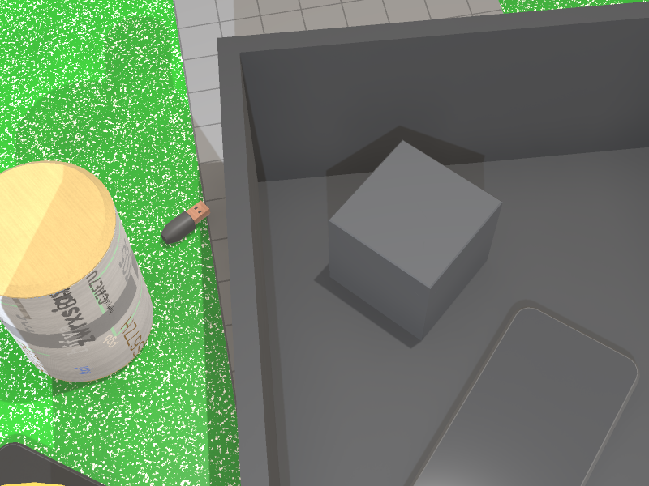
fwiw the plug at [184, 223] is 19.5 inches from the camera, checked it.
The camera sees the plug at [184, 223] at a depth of 19.5 inches.
